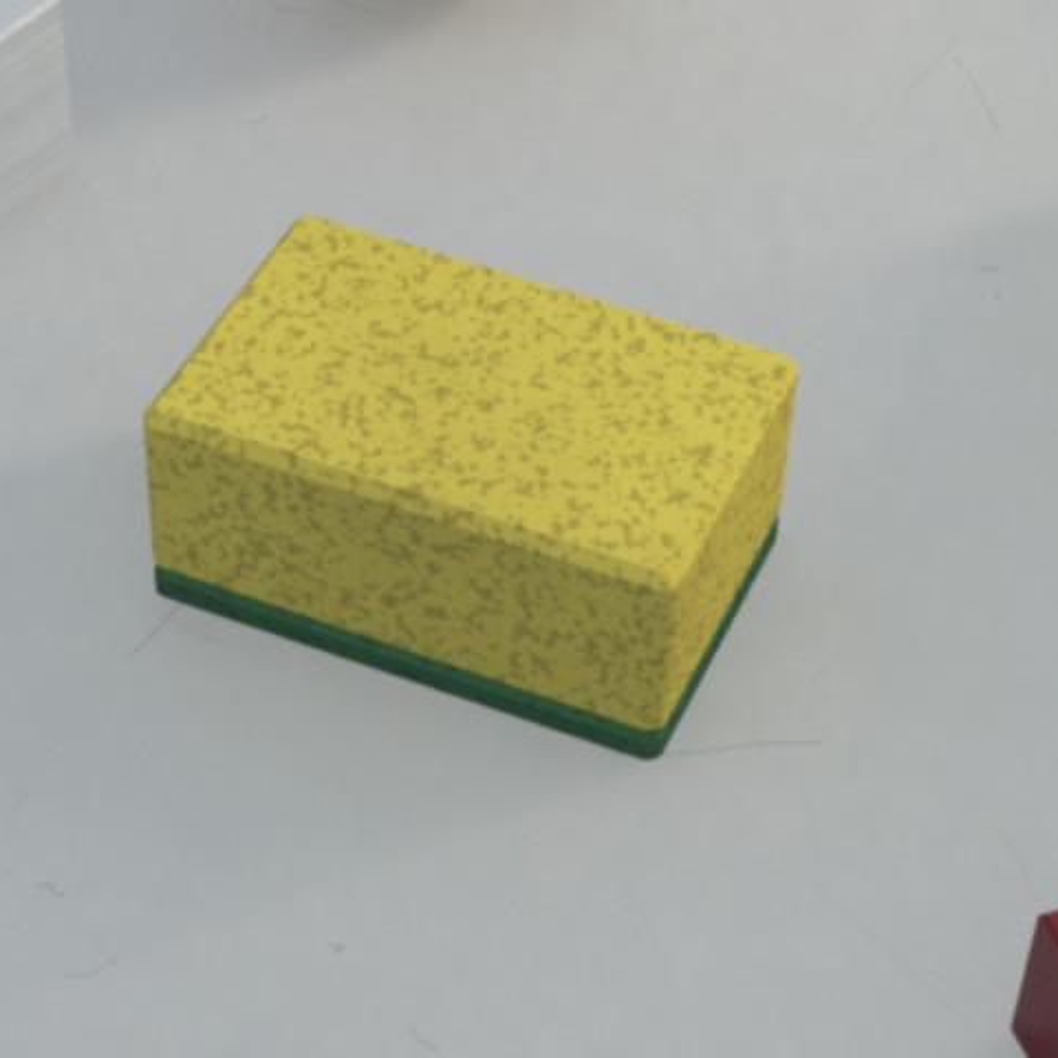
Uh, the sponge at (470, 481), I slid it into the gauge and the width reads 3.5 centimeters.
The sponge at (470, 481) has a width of 3.5 centimeters.
